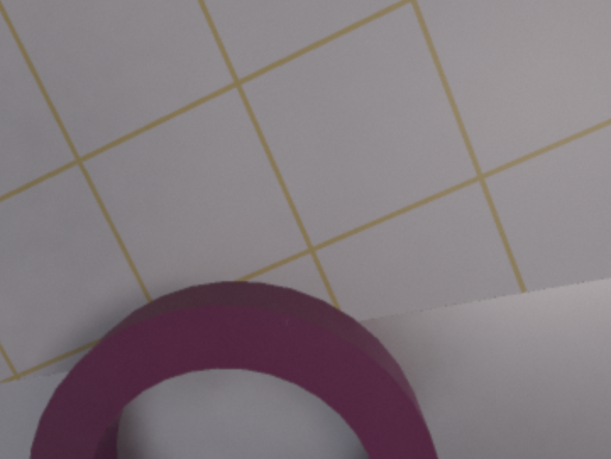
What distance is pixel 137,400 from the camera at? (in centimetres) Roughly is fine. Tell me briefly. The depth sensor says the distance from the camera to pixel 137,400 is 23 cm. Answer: No need to estimate: it's 23 cm.
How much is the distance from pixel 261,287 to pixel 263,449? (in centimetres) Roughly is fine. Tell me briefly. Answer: 7 cm
